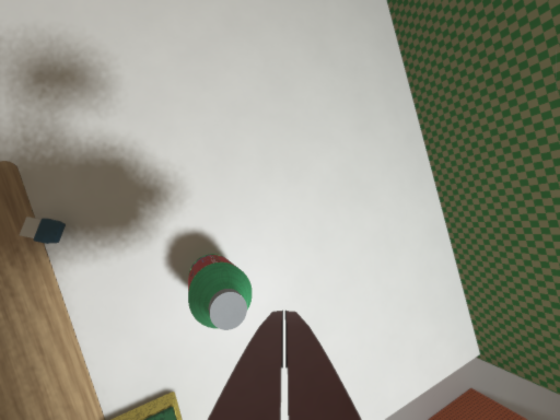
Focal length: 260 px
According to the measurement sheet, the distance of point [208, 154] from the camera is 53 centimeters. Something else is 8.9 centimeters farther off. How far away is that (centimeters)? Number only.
61.9

